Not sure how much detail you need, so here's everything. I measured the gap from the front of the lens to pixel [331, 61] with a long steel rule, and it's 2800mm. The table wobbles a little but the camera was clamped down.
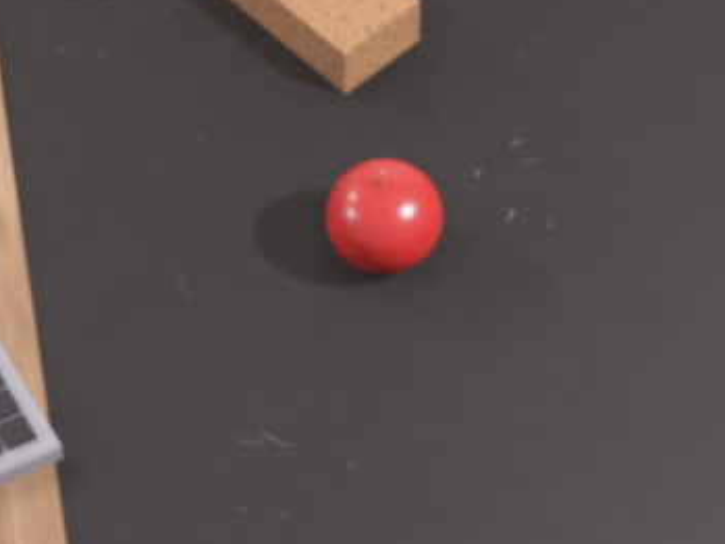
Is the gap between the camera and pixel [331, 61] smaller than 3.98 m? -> Yes
